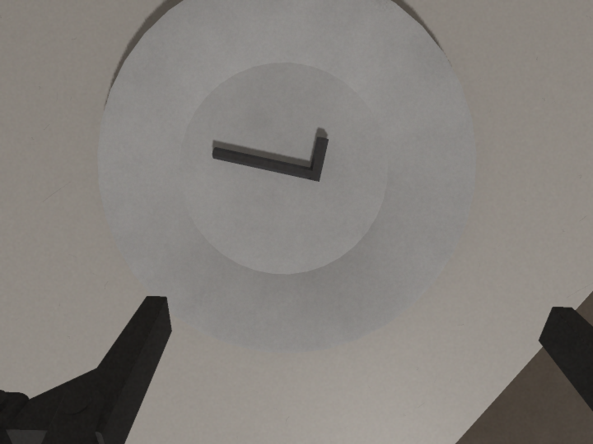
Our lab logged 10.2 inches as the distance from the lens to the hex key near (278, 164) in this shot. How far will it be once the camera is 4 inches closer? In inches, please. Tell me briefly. It works out to 6.2 inches.
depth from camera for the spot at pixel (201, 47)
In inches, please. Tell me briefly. 10.1 inches.
